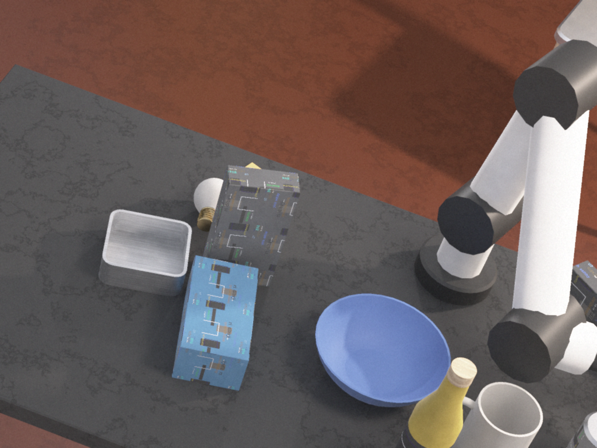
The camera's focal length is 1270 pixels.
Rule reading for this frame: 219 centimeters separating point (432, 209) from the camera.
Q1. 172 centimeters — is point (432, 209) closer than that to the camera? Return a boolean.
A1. False

